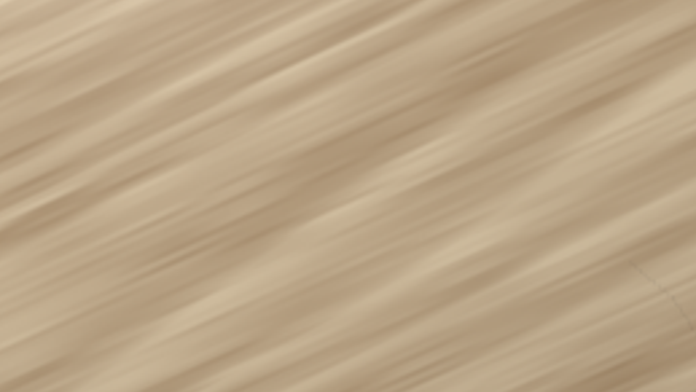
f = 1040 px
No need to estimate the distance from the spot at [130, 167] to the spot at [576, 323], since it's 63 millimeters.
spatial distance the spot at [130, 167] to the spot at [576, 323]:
63 millimeters
